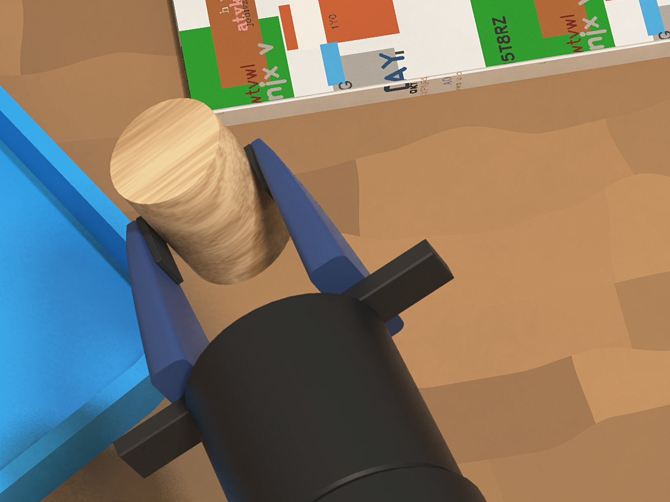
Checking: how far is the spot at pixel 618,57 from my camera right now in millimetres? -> 1127
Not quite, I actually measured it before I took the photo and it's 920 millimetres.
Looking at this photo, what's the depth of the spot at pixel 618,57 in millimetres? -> 920
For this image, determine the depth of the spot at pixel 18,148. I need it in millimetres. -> 898
